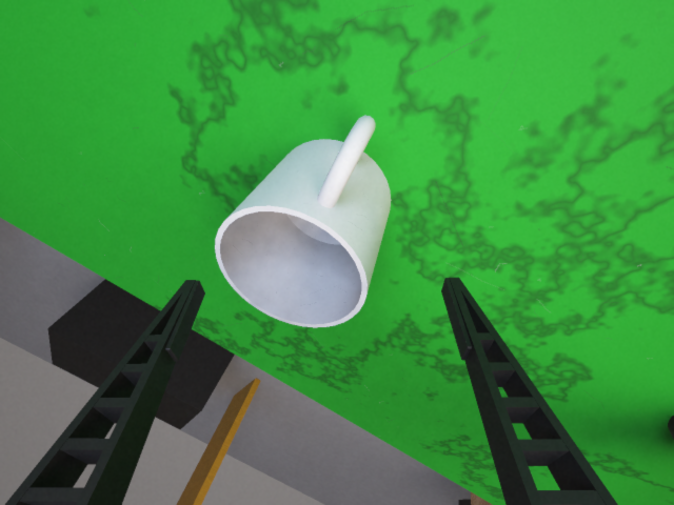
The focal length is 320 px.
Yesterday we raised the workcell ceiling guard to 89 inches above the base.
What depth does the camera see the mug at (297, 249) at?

About 10 inches from the camera.

